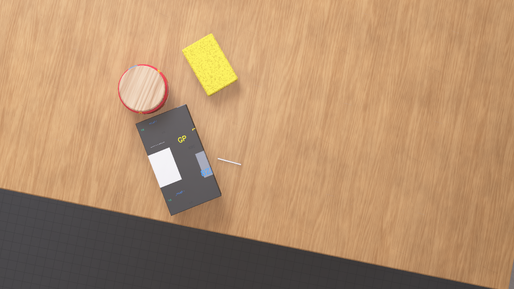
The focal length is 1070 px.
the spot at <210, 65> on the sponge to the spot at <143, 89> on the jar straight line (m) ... 0.14
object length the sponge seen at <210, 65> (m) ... 0.09
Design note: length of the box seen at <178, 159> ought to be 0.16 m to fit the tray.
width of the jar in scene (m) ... 0.09
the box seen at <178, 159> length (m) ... 0.17
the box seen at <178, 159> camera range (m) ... 1.8
